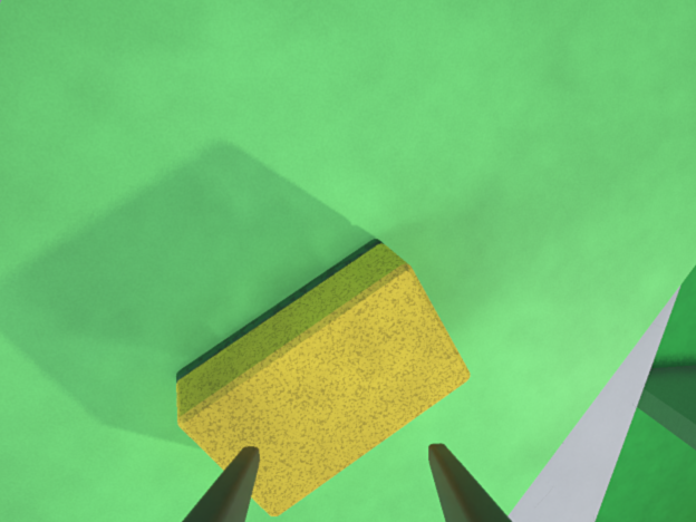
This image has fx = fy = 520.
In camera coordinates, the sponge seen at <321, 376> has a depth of 196 millimetres.
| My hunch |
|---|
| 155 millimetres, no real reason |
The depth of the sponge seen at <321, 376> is 196 millimetres.
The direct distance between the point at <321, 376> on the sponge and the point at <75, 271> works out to 98 millimetres.
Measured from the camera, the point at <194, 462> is 232 millimetres away.
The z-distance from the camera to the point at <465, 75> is 209 millimetres.
